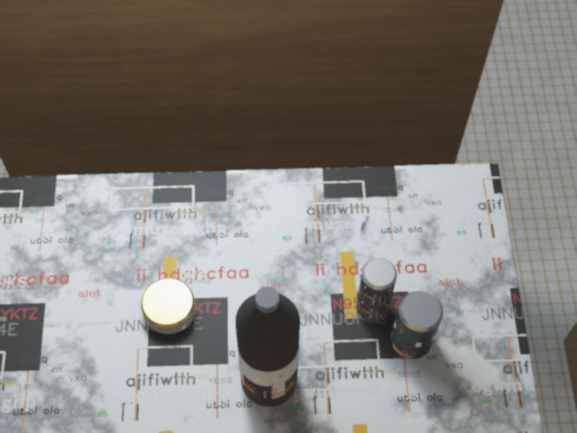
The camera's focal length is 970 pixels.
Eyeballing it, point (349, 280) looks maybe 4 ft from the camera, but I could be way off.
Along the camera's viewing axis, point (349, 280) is 5 ft out.
